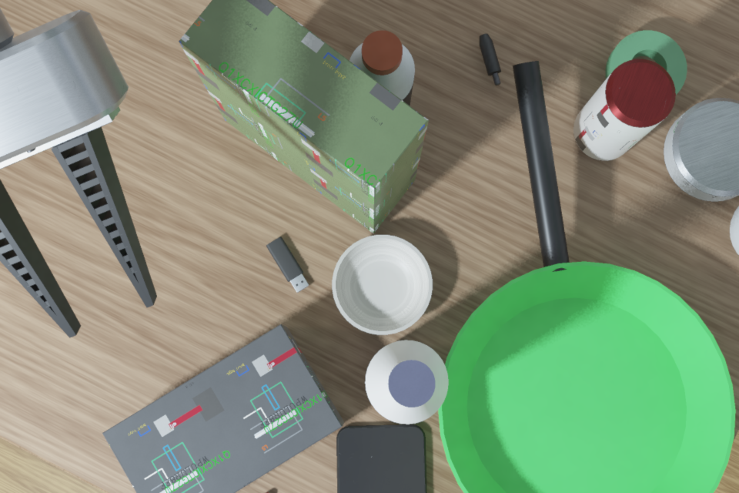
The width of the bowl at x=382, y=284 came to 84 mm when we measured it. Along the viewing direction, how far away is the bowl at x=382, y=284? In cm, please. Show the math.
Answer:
Actual size = 8.4 cm (your figure)
Edge pixels: (332, 285), (432, 285)
Size in the image = 432 - 332 = 100 px
Focal length ≈ 1040 px
Distance = focal length × actual size / size in the image = 1040 × 8.4 / 100 = 87.4 cm
